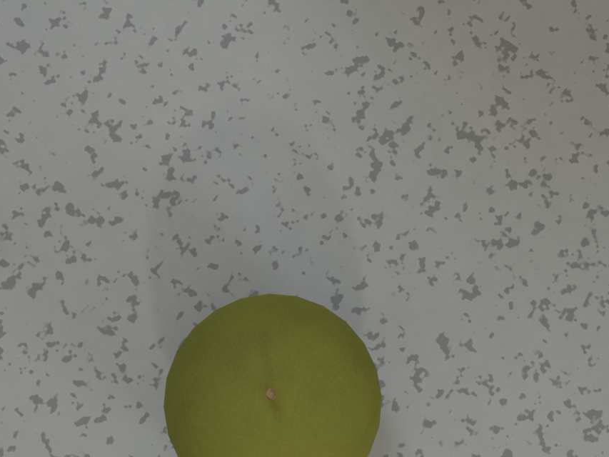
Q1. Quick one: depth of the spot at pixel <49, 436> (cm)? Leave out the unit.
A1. 47.9

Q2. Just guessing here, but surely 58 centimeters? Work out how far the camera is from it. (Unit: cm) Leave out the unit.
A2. 47.9

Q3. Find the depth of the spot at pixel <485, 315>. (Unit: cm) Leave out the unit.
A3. 48.6

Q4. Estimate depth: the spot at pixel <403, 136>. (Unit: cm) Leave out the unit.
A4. 49.5

